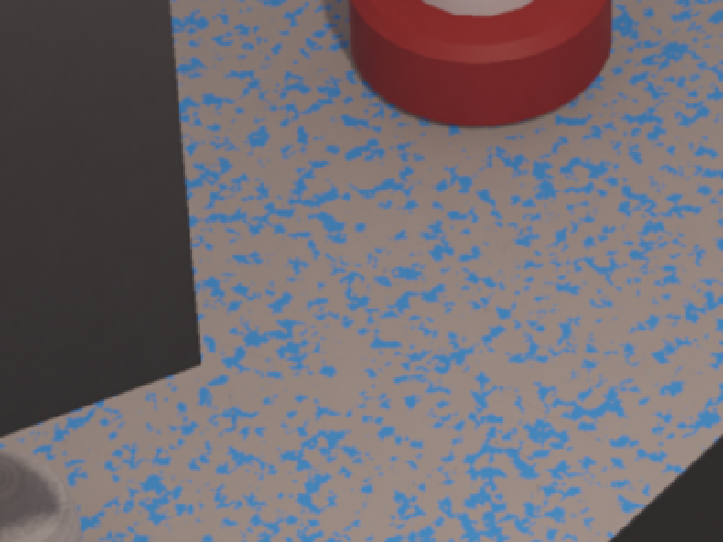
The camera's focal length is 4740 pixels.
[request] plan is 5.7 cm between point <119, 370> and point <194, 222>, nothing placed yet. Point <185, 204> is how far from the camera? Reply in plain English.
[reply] It's 122.5 cm away.
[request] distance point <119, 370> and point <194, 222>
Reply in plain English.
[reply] Approximately 24.8 cm.
